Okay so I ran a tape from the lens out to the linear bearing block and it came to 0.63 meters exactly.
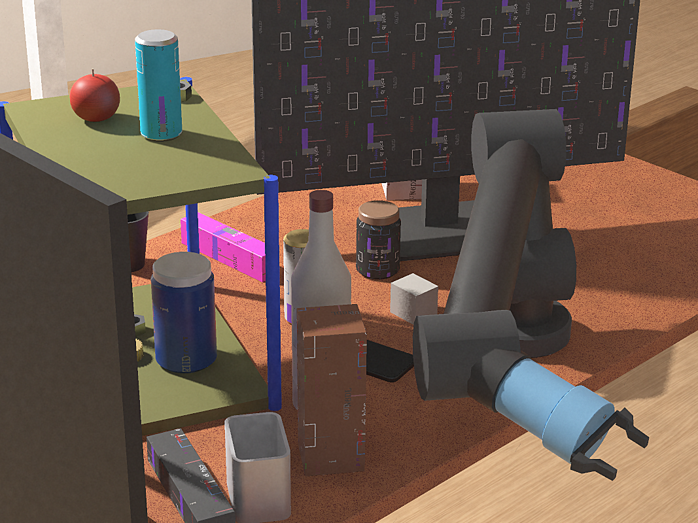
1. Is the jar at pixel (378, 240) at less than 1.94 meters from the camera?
No
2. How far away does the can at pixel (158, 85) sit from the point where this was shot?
1.91 meters
